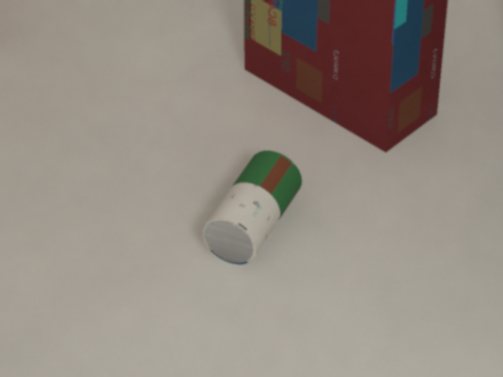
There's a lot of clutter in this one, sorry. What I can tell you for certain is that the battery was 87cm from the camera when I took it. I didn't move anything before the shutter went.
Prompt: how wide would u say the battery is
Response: 3cm.

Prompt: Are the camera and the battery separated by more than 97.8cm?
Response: No.

